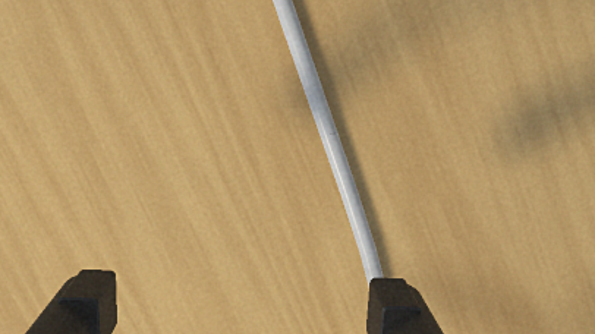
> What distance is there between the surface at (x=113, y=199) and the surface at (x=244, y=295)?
62 millimetres.
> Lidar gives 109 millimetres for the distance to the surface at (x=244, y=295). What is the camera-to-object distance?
109 millimetres.
